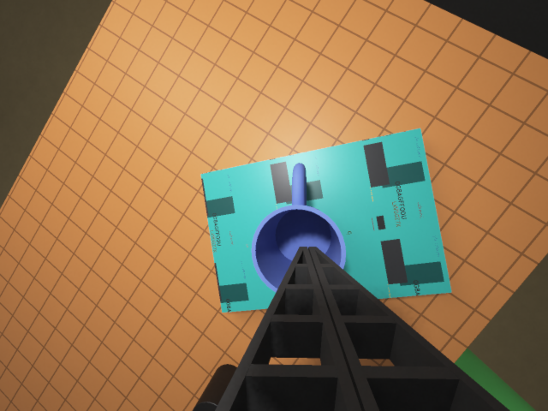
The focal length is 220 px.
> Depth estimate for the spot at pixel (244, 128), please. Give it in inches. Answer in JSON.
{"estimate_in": 10.9}
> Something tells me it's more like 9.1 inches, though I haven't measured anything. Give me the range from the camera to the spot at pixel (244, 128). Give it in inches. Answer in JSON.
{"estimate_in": 10.9}
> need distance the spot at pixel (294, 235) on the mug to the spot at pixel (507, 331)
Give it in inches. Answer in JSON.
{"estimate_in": 53.4}
